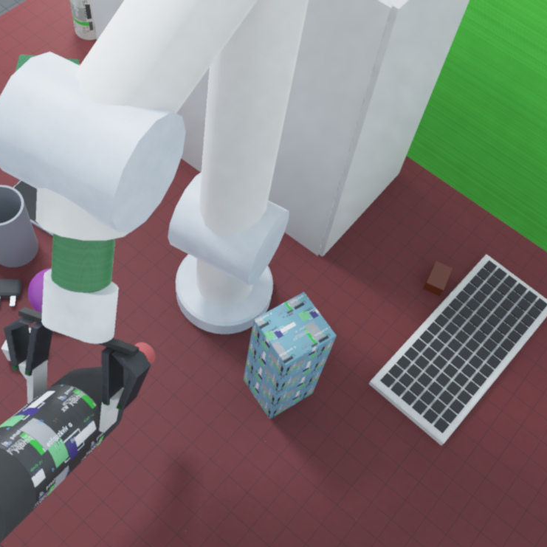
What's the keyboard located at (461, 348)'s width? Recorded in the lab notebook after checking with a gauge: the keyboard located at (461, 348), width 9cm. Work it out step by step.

Real span = 9.0 cm, as given
No estimate is needed, so the answer is 9.0 cm.
